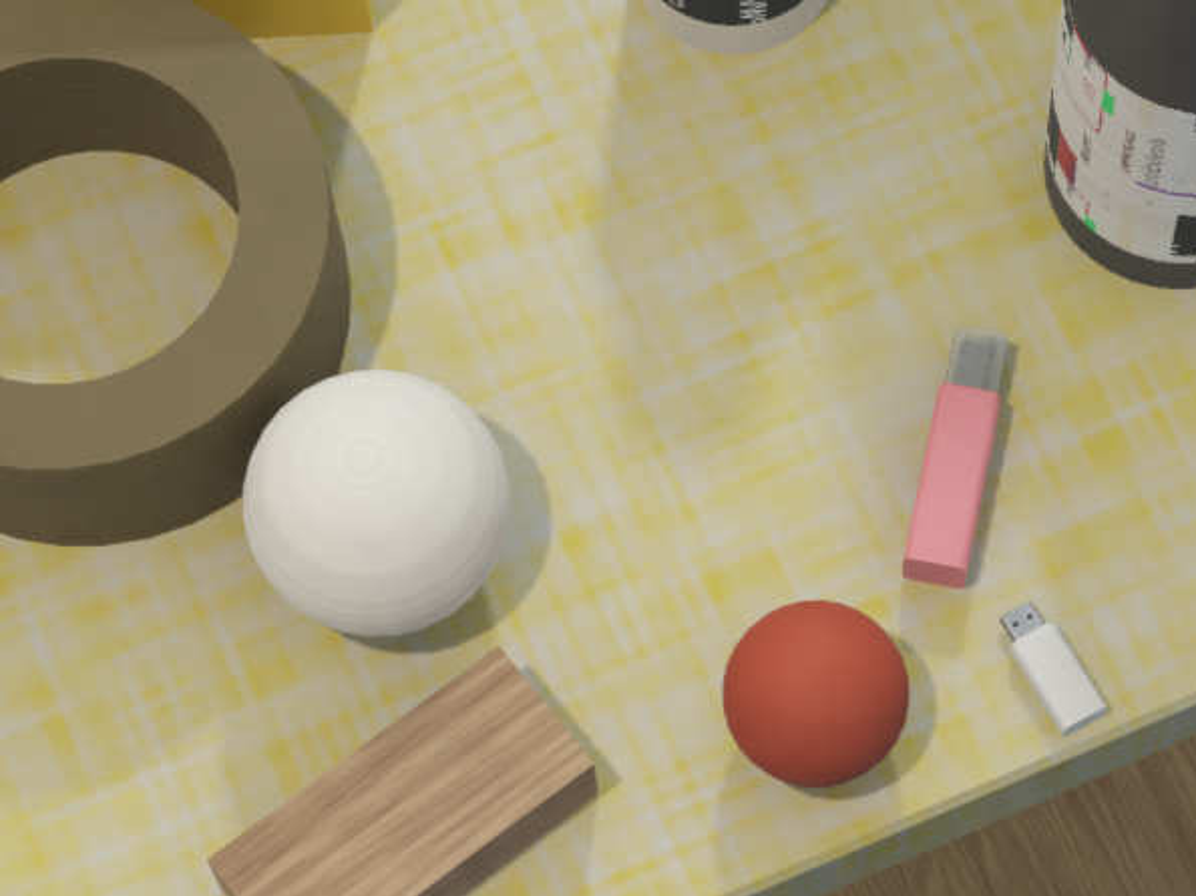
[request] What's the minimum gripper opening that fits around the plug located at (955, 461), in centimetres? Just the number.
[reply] 1.4
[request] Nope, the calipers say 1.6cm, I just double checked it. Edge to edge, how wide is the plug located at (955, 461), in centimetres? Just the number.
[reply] 1.6
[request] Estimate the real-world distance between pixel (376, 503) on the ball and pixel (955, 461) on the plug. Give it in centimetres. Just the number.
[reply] 15.4
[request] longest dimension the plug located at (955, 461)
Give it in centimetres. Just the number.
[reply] 7
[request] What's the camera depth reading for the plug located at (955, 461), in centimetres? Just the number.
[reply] 112.5
